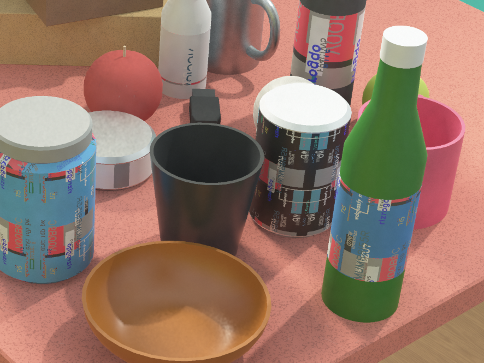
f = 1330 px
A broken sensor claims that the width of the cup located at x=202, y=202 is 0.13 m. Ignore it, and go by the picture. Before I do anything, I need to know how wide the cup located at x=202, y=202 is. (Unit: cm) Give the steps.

Depth ~ 103.2 cm
Endpoints: (152, 174), (253, 195)
Apparent size = sqrt((253 - 152)**2 + (195 - 174)**2) = 103 px
Real size = depth * apparent size / focal length = 103.2 * 103 / 1330 = 8.0 cm
